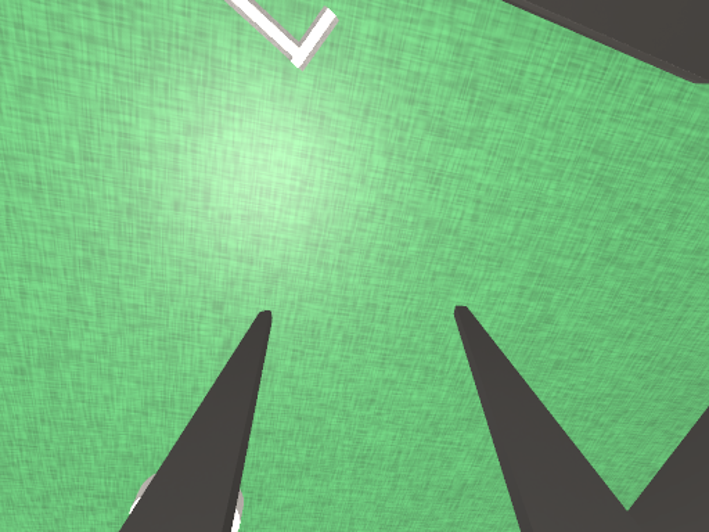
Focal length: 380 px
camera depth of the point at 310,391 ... 296 mm.
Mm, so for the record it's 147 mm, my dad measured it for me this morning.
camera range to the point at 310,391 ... 147 mm.
